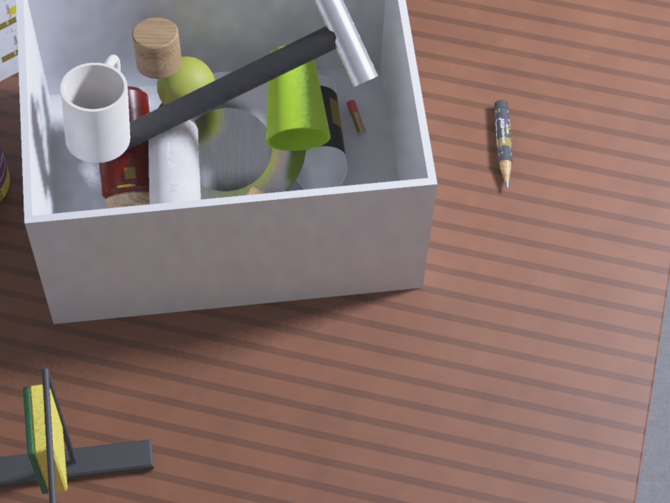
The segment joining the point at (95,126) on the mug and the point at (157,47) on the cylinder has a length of 0.13 m.
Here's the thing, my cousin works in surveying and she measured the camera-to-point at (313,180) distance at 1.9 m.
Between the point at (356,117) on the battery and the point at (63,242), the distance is 0.43 m.
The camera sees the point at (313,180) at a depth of 1.9 m.
